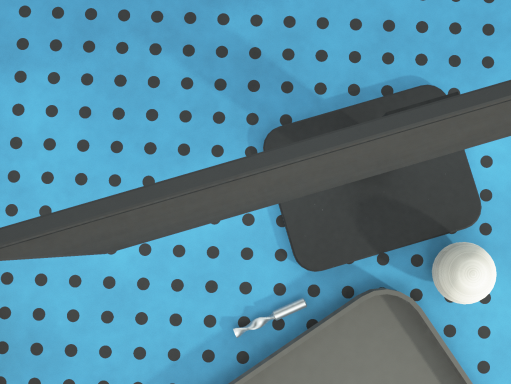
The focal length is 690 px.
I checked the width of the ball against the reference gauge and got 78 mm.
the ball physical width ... 78 mm
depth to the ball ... 859 mm
